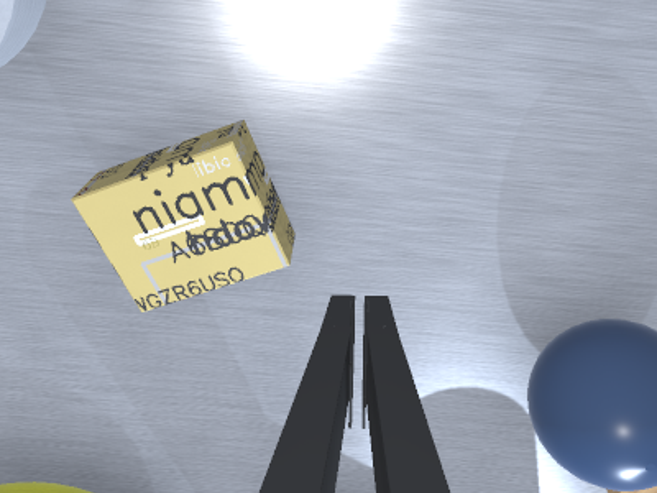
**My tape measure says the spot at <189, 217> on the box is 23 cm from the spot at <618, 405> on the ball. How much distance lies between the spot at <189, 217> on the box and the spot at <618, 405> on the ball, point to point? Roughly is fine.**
The stated value is 23 cm.

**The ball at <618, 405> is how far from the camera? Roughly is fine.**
It's 29 cm away.

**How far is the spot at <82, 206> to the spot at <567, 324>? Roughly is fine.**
It comes to 28 cm.

